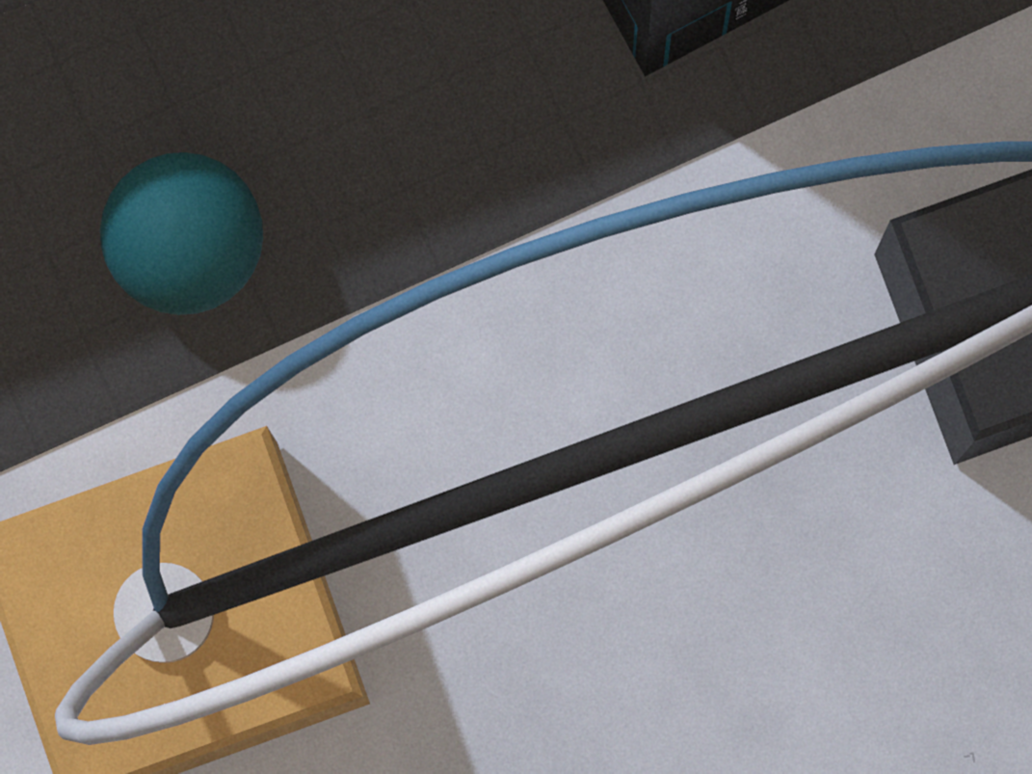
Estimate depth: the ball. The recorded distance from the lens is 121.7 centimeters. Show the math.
Depth ≈ 121.7 cm, as given
Answer: 121.7 cm
